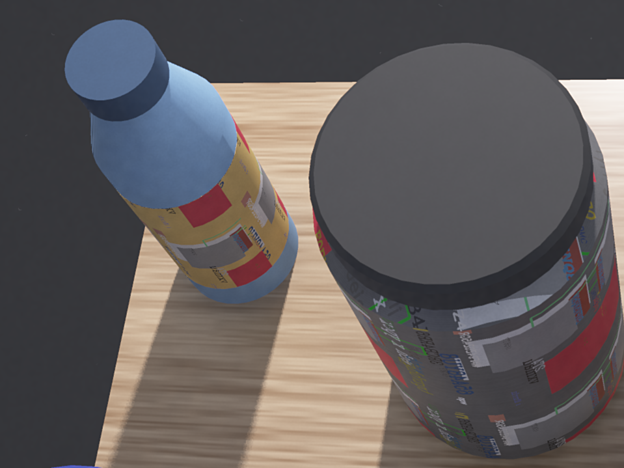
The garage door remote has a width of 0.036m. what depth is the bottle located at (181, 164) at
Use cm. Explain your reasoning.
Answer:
Actual span: about 4.7 cm
Edges: (126, 202), (233, 118)
Span in pixels = sqrt((233 - 126)^2 + (202 - 118)^2) = 136 px
Focal length: about 1340 px
Depth = focal length * actual span / span in pixels = 1340 * 4.7 / 136 = 46.3 cm
